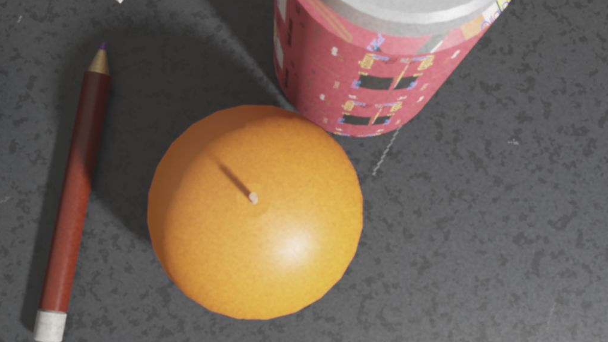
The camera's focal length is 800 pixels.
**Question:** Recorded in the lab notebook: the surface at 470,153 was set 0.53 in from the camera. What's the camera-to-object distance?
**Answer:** It looks closer to 13.7 in, so I'd double-check that 0.53 in.

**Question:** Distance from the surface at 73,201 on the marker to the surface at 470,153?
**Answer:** 6.7 in

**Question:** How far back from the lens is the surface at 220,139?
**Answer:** 10.9 in

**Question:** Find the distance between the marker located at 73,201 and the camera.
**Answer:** 12.9 in

